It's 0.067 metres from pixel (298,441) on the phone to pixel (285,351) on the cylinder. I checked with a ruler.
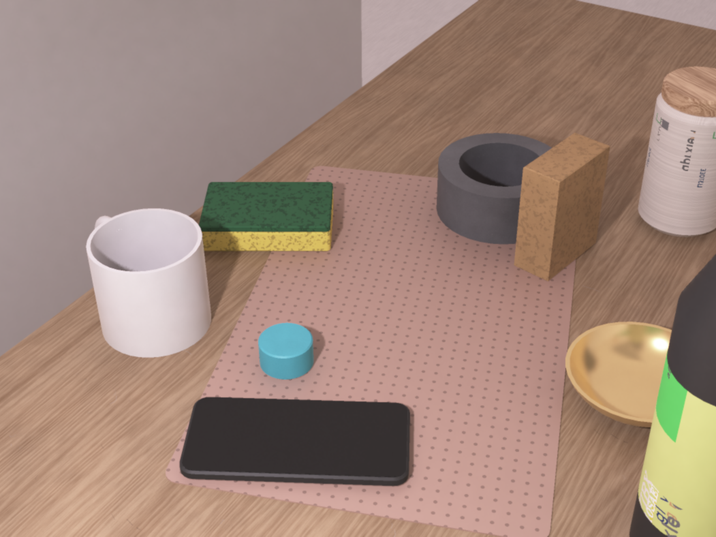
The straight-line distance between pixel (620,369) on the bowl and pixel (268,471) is 0.23 metres.
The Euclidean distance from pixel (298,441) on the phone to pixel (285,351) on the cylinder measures 0.067 metres.
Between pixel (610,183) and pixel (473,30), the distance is 0.304 metres.
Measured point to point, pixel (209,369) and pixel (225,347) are 0.022 metres apart.
